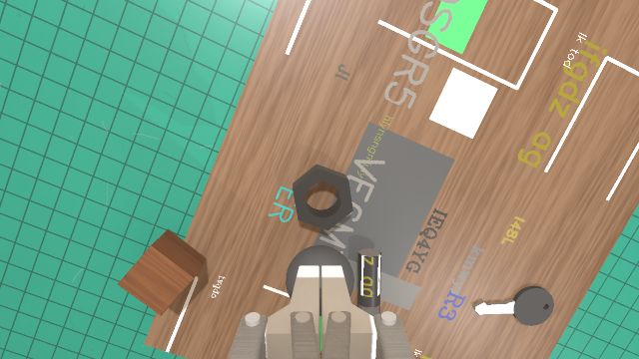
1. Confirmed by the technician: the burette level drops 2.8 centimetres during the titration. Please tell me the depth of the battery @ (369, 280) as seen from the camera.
23 centimetres.
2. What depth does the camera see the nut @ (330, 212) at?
22 centimetres.
